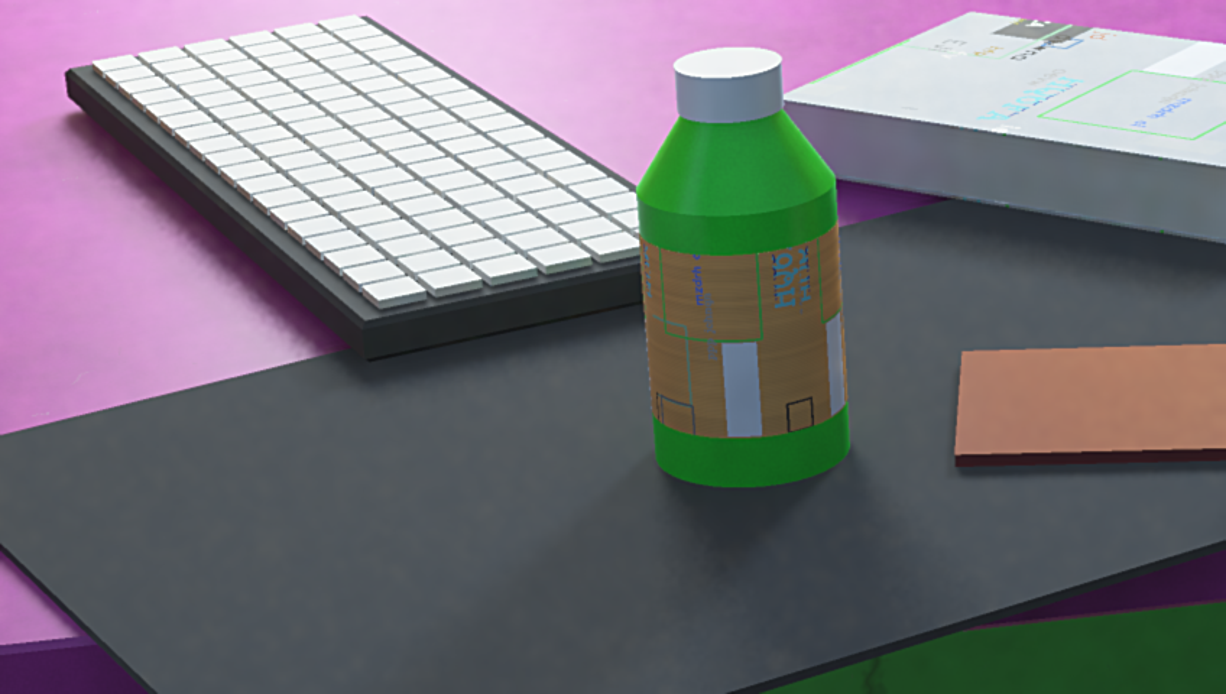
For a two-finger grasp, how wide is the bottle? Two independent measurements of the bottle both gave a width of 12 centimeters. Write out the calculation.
True size ~ 12.0 cm (your figure)
Answer: 12.0 cm
